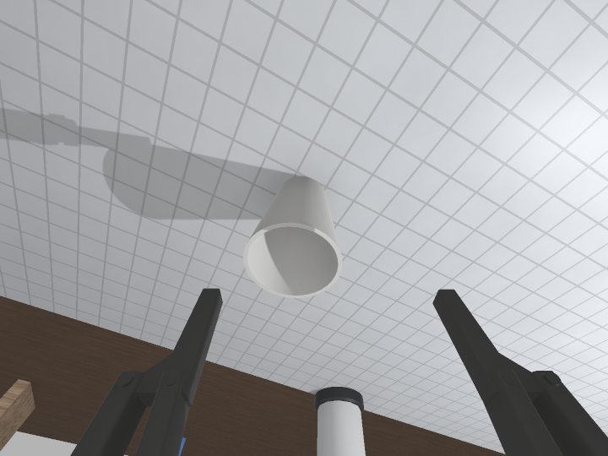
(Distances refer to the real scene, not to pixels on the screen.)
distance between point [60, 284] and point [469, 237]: 0.514m
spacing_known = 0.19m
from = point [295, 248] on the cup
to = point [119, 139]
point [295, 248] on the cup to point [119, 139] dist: 0.19m
